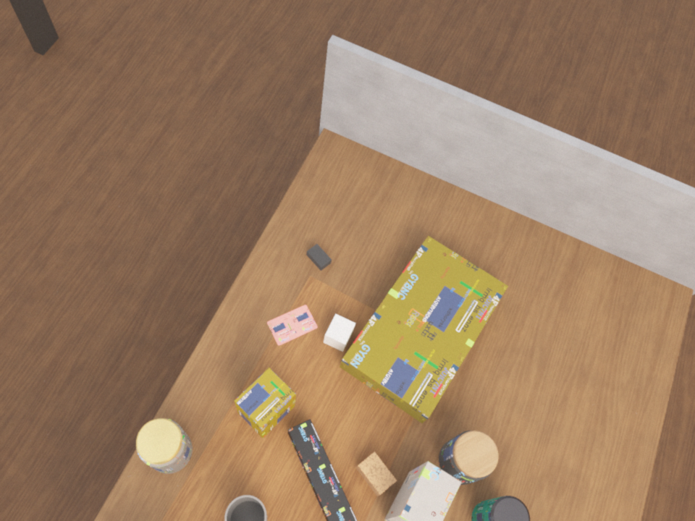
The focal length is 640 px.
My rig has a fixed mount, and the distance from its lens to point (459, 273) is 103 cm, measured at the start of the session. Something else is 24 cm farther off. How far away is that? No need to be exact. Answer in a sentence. It works out to 127 cm.
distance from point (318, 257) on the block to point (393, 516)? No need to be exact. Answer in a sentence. I get 42 cm.
